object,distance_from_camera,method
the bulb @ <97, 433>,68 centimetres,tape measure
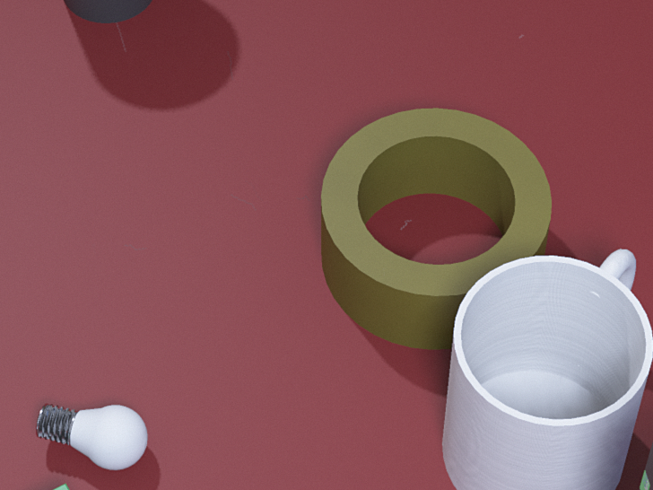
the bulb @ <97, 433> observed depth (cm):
68
